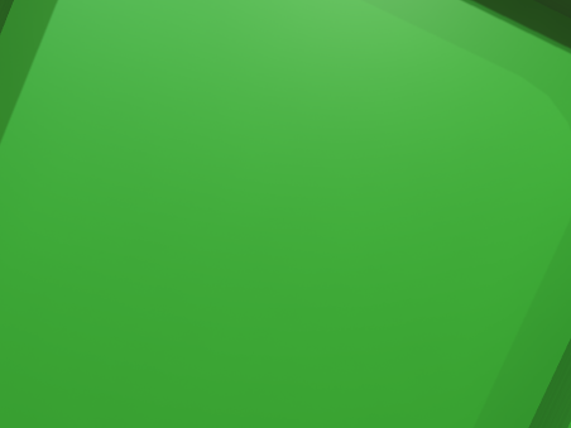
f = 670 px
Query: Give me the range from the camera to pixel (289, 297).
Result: approximately 10.9 inches
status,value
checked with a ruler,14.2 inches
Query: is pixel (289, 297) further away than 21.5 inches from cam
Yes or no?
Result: no
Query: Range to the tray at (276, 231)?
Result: approximately 14.1 inches
